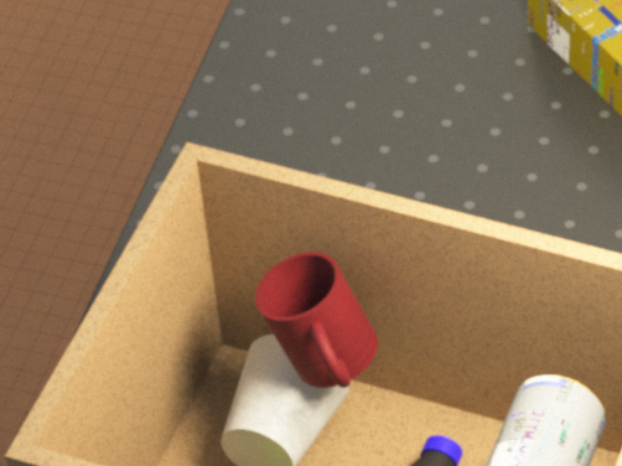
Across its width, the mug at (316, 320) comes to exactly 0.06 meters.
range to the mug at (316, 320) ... 1.75 meters
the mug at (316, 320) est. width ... 0.06 meters
